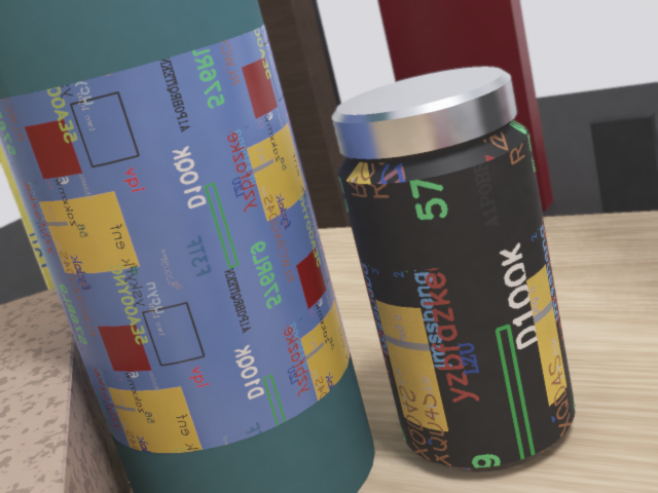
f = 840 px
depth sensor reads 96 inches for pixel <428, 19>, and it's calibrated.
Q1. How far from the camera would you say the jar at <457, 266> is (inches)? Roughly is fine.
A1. 8 inches

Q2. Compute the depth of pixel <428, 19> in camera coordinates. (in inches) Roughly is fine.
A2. 96 inches

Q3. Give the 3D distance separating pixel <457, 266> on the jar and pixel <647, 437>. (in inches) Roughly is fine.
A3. 3 inches

